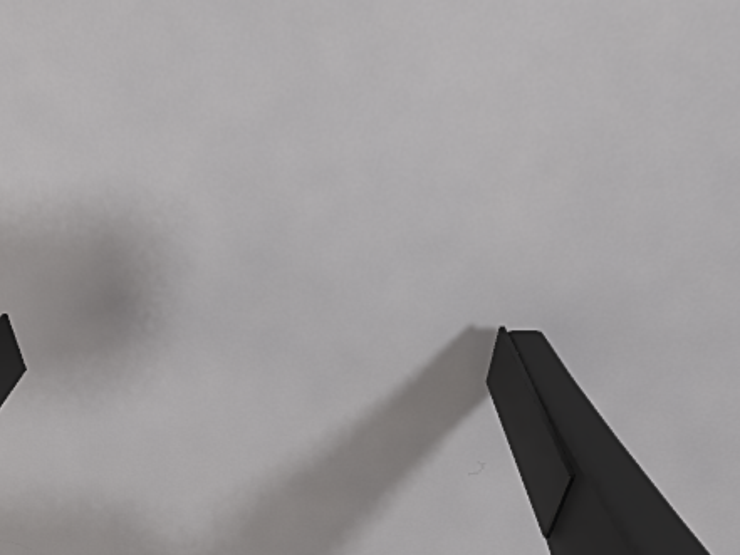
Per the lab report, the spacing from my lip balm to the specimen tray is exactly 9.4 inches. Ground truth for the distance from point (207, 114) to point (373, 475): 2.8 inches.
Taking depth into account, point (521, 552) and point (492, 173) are 3 inches apart.
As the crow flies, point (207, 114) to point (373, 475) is 2.8 inches.
